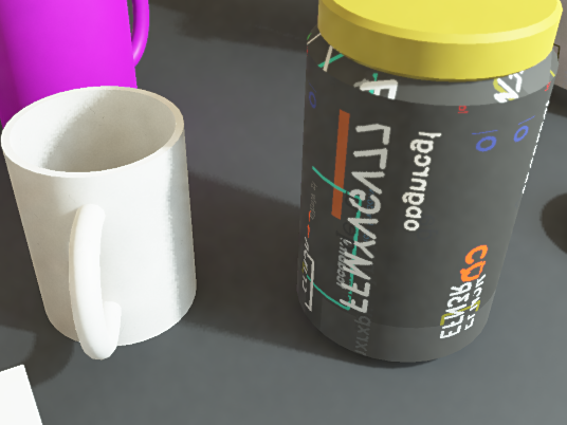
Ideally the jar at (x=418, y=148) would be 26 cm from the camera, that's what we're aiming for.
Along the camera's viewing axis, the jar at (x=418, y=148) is 21.8 cm out.
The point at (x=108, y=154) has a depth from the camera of 30.7 cm.
